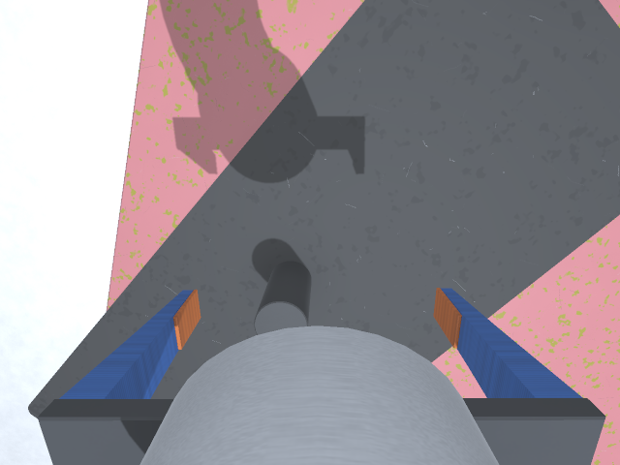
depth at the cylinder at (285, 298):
8.5 inches
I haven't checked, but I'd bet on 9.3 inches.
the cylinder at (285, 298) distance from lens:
8.5 inches
